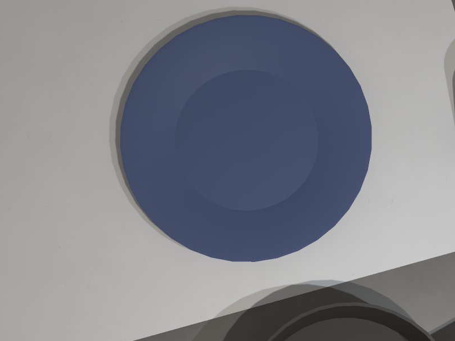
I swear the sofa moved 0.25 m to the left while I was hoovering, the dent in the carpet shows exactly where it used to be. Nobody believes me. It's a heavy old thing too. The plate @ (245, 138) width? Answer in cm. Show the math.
Distance from the camera ≈ 130.2 cm
Endpoints: (120, 138), (371, 138)
Span in pixels = 371 − 120 = 251 px
Focal length ≈ 1320 px
True span = distance from the camera × span in pixels / focal length = 130.2 × 251 / 1320 = 24.8 cm
